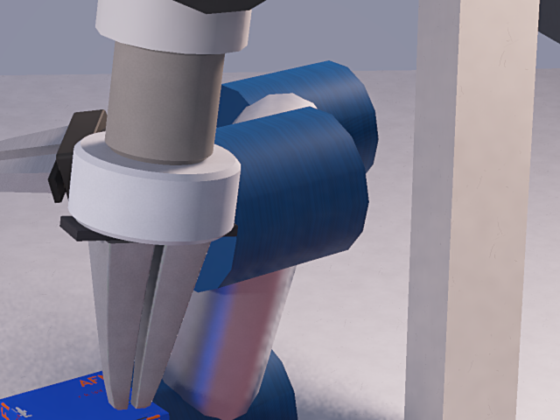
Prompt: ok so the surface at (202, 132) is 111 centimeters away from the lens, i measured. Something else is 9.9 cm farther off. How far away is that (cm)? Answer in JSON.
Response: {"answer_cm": 120.9}

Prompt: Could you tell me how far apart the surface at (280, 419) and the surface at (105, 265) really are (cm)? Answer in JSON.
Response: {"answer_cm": 48.4}

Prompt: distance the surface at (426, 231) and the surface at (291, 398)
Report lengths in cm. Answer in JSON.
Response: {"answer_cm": 218.8}

